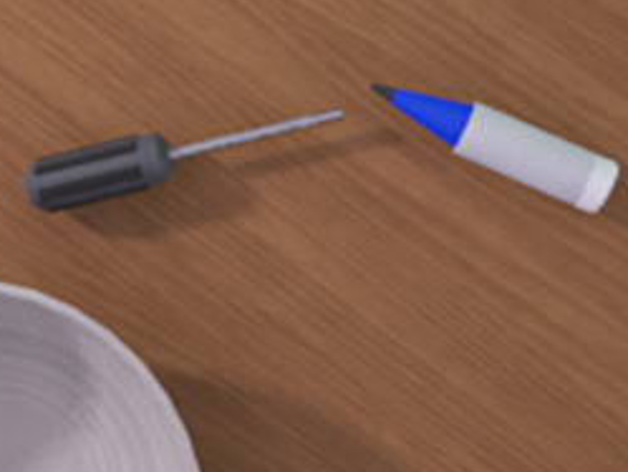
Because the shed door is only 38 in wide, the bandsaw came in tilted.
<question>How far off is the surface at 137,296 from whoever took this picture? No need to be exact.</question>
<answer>about 17 in</answer>
